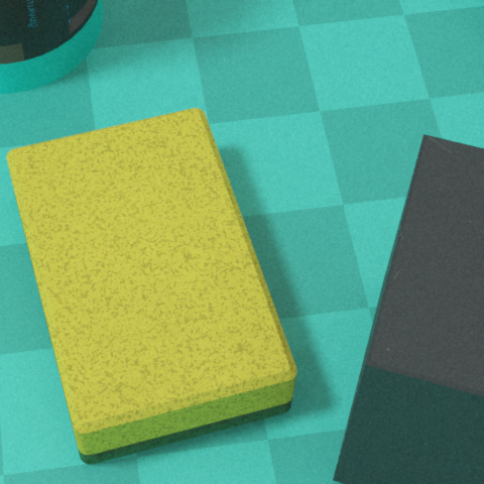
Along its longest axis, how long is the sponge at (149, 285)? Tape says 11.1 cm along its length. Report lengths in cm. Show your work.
True size: about 11.1 cm (your figure)
No estimate is needed, so the answer is 11.1 cm.
